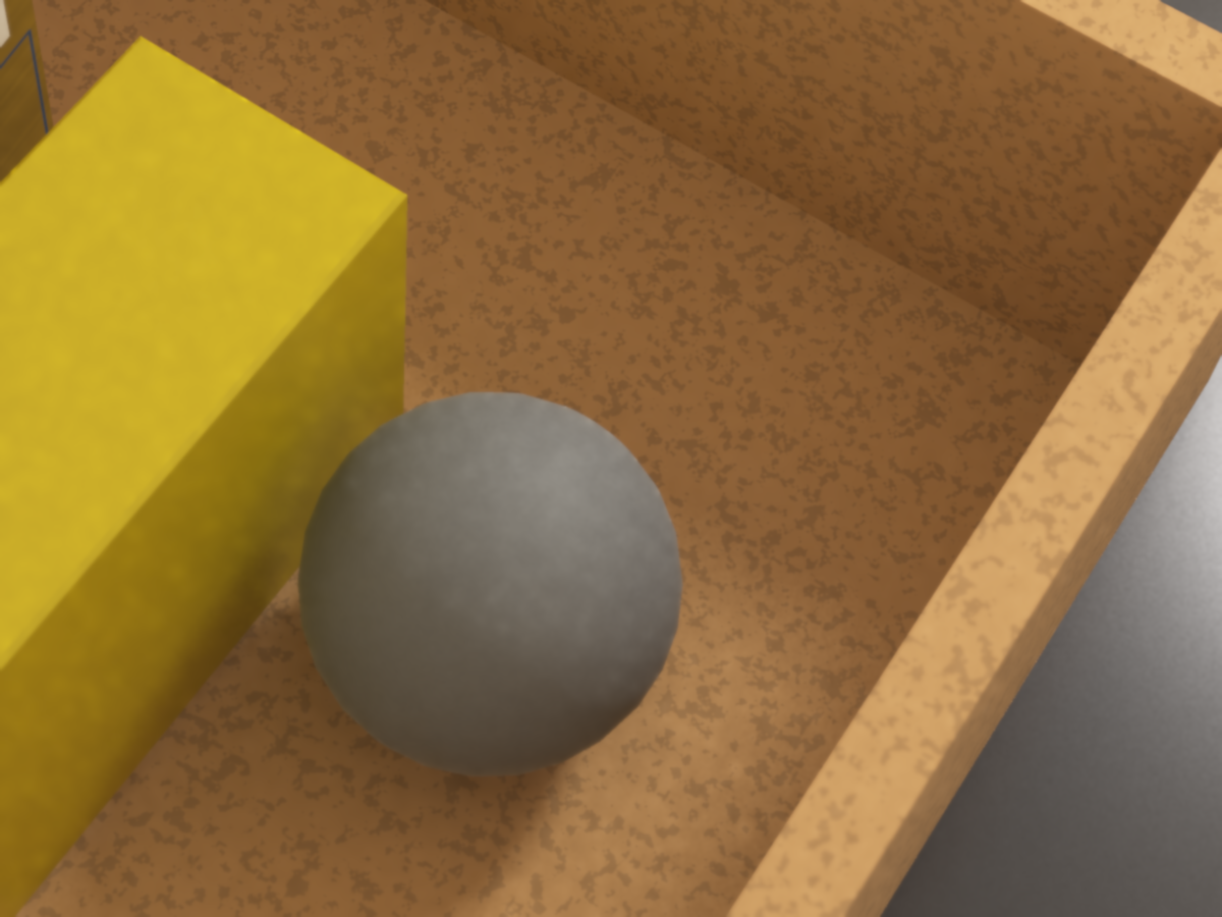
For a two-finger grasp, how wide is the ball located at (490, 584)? 52 mm.
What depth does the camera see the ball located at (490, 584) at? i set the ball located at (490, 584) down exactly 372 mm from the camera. 372 mm.
